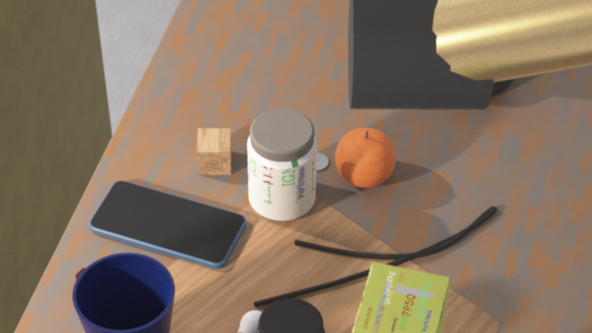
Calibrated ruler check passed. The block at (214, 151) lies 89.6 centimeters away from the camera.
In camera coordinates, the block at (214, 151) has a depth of 89.6 centimeters.
